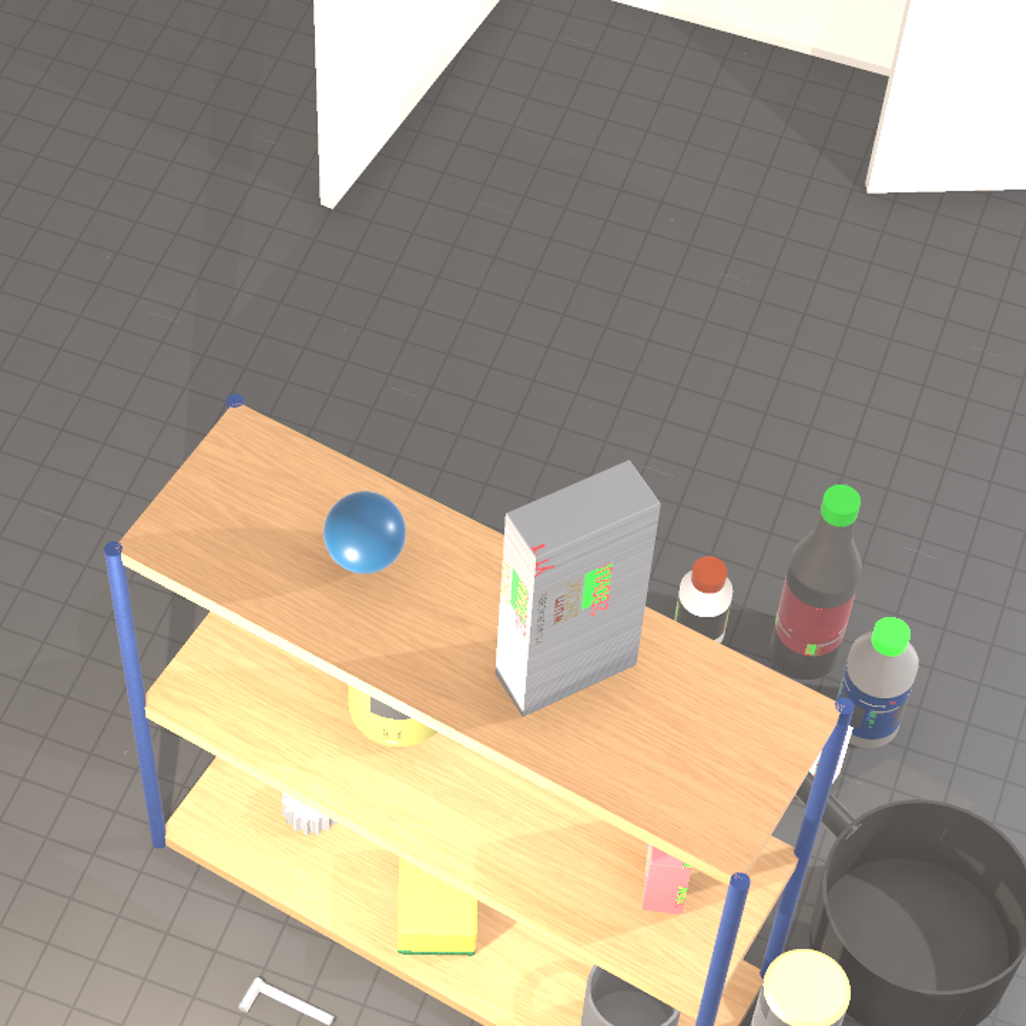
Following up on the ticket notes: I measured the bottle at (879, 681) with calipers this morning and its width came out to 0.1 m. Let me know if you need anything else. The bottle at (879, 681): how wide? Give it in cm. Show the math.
Real span ≈ 10.0 cm (your figure)
Answer: 10.0 cm
